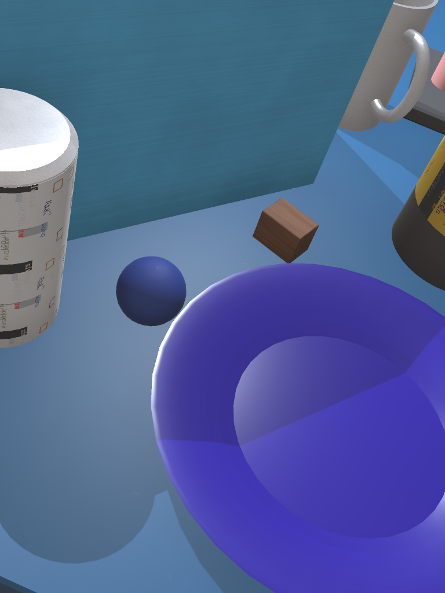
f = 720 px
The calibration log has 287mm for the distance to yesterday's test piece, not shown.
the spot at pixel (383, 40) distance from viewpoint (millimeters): 546
